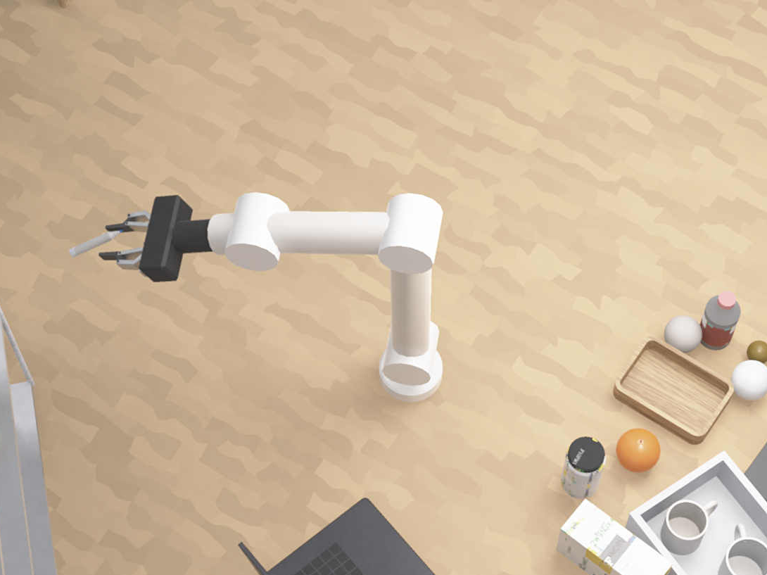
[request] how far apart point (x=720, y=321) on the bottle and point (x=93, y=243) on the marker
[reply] 1.07 m
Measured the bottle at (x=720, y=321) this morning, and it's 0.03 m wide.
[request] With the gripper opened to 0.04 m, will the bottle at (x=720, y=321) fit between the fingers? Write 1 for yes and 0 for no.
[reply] 1
